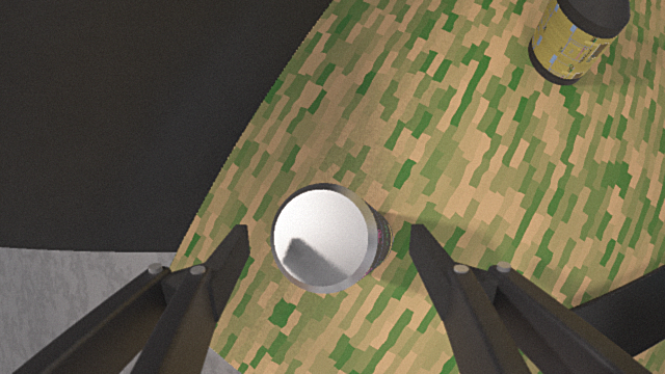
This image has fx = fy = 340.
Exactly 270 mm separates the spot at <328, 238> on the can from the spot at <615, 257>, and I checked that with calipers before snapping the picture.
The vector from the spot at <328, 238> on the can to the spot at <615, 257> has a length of 270 mm.
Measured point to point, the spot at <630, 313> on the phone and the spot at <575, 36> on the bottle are 243 mm apart.
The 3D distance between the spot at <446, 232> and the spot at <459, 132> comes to 87 mm.
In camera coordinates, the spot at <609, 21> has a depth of 158 mm.
